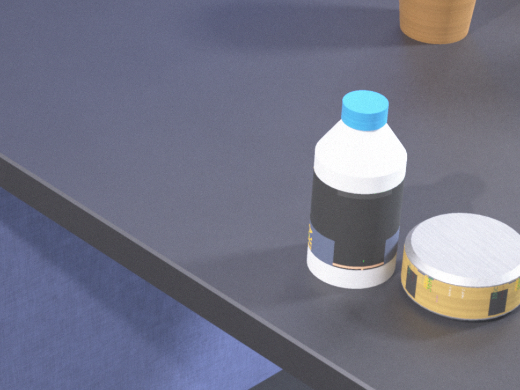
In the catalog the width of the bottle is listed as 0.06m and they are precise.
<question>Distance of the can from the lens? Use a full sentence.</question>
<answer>The can has a depth from the camera of 1.33m.</answer>
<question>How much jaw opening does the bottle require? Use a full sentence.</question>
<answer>The span of the bottle from edge to edge is 0.06m.</answer>
